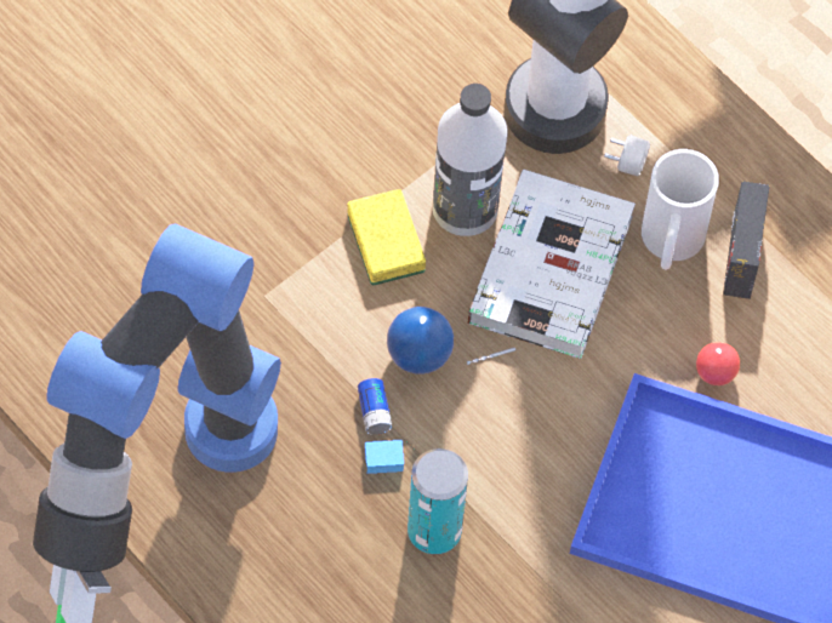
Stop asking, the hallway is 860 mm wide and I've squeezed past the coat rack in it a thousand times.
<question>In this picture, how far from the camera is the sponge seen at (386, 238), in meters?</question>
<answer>3.36 metres</answer>
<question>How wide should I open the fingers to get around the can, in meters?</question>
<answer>0.05 metres</answer>
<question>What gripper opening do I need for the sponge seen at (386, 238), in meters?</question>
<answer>0.06 metres</answer>
